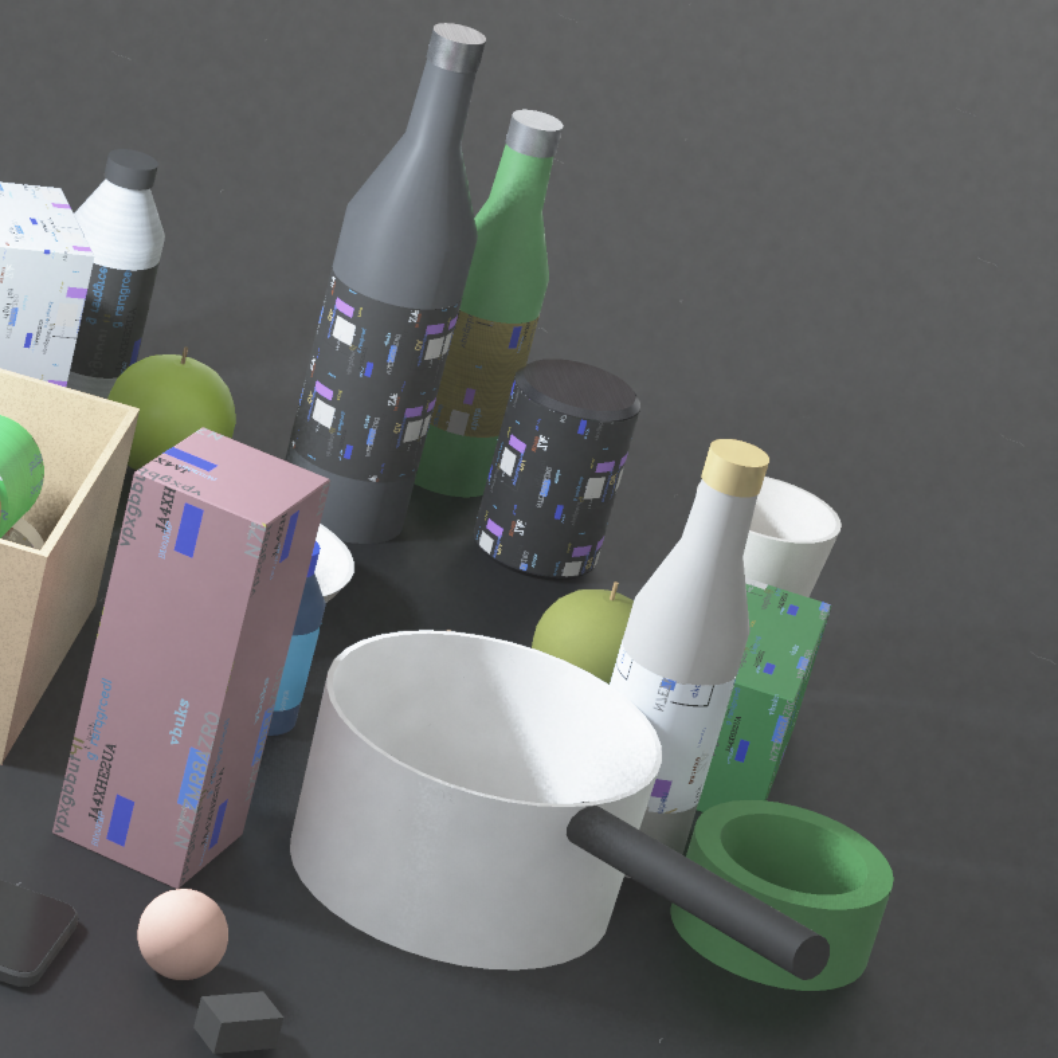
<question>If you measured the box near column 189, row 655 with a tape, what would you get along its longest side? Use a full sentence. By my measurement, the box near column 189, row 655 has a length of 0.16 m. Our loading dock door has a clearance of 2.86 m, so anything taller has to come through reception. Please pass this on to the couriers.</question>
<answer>The overall length of the box near column 189, row 655 works out to 0.16 m.</answer>
